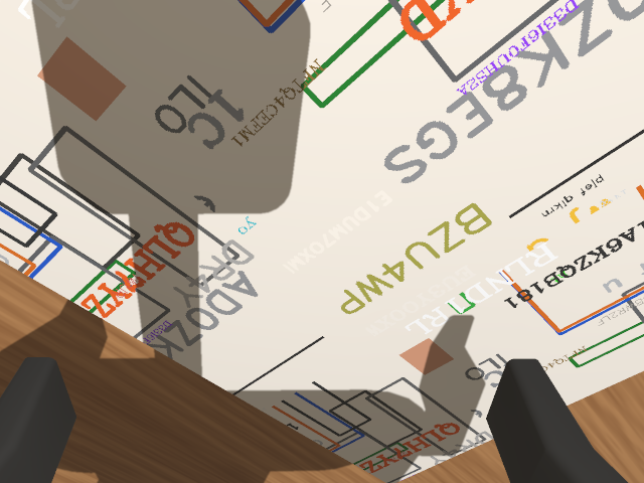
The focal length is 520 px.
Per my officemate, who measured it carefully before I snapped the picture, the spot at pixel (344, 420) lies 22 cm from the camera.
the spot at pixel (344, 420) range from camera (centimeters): 22
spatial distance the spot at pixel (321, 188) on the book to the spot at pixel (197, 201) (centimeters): 4
